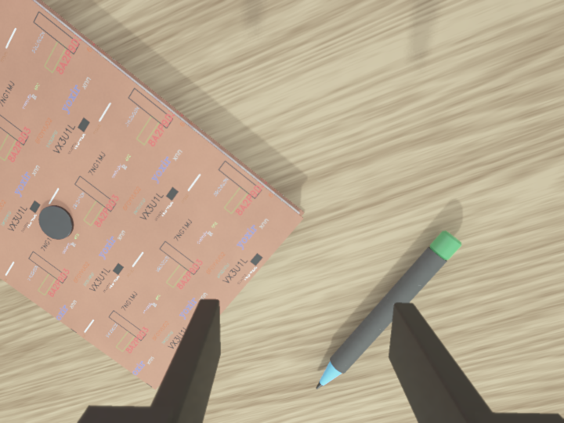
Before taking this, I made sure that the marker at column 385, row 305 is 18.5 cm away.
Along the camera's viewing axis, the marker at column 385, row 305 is 18.5 cm out.
